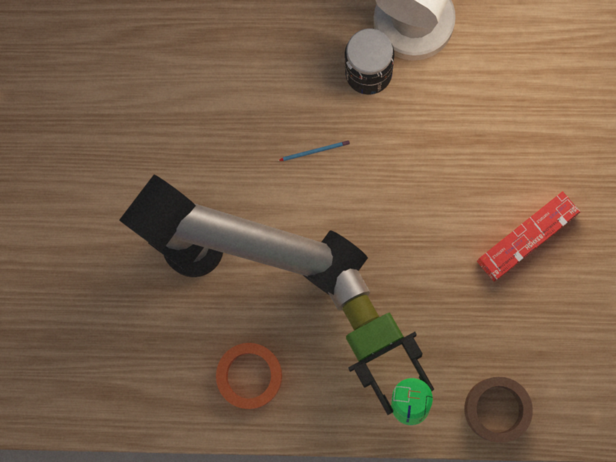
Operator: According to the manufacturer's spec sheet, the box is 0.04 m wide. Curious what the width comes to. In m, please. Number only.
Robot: 0.04
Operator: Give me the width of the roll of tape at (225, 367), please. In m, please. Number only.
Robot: 0.1
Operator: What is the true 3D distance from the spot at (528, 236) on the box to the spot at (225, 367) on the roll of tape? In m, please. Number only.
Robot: 0.49
